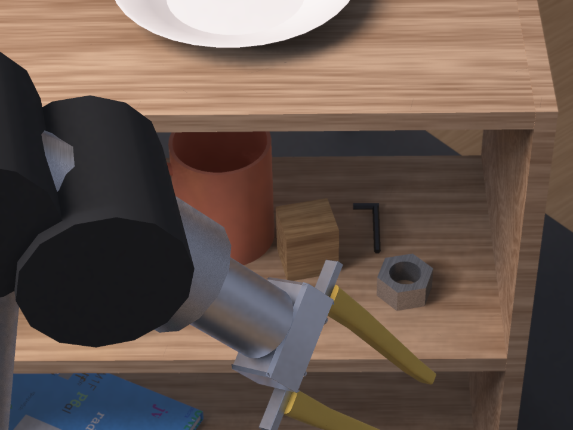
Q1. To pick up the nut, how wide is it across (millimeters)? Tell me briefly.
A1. The span of the nut from edge to edge is 42mm.

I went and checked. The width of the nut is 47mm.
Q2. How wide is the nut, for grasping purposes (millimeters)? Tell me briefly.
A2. Measured across, the nut comes to 47mm.

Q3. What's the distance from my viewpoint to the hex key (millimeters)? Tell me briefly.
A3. Relative to the camera, the hex key sits at a depth of 1380mm.

